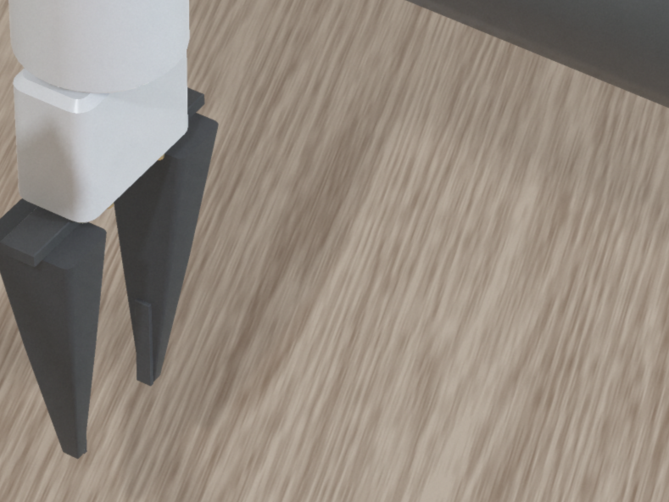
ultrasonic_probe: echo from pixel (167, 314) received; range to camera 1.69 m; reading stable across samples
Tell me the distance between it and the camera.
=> The answer is 1.69 m.
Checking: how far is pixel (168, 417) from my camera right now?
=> The depth is 1.85 m.
